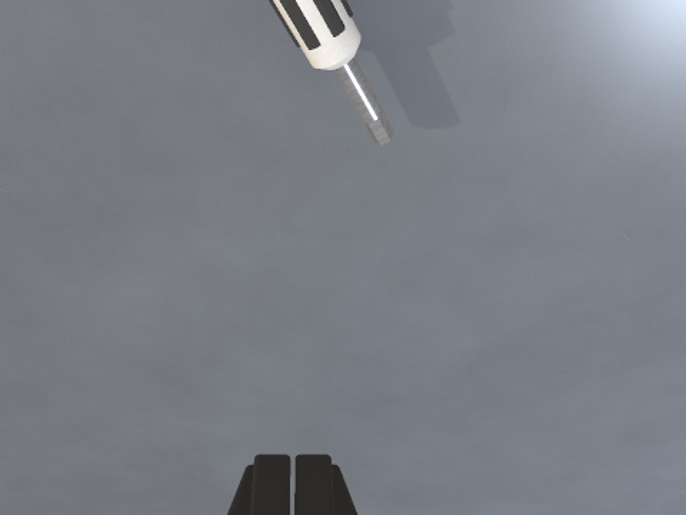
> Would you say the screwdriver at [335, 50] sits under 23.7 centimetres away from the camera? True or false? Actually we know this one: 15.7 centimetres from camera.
true
